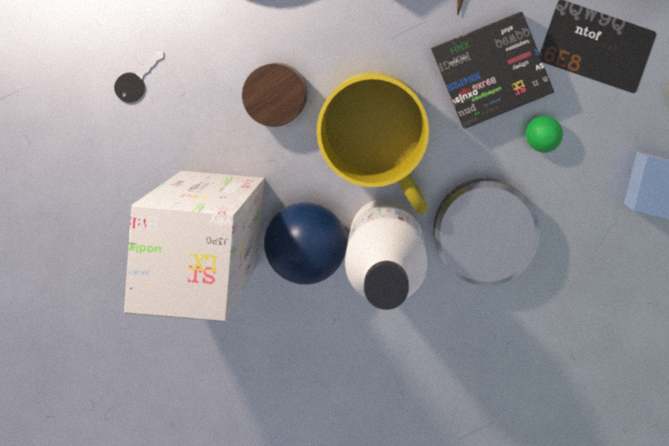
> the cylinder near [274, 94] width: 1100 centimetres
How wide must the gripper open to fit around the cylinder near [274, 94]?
Roughly 5.2 centimetres. The 1100 centimetres figure must have the wrong number or unit.
